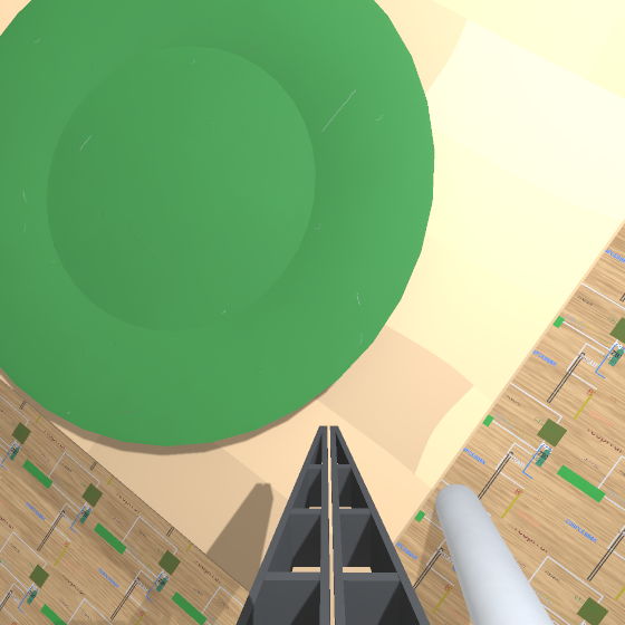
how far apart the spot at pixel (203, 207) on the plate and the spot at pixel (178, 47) 9.1 cm.
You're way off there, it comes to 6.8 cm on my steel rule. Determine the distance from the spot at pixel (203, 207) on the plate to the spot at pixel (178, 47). 6.8 cm.
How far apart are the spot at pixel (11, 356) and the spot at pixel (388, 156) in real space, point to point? 16.6 cm.
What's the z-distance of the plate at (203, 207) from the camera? 15.7 cm.
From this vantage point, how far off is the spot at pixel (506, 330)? 14 cm.
